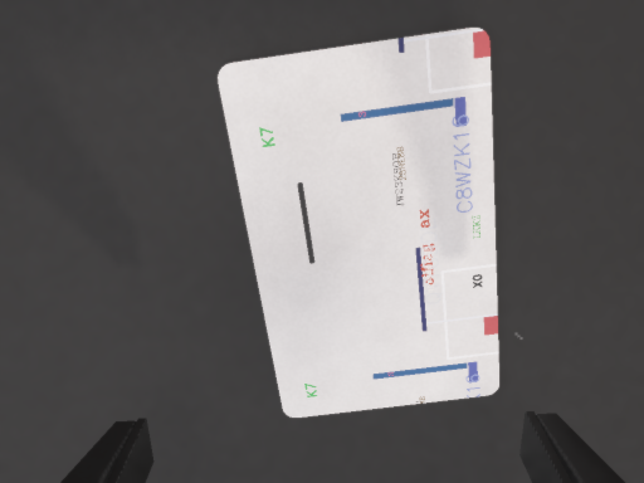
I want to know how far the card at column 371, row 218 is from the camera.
The card at column 371, row 218 is at a depth of 12 centimeters.
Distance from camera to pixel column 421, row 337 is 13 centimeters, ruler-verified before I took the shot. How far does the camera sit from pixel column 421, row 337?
Relative to the camera, pixel column 421, row 337 sits at a depth of 13 centimeters.
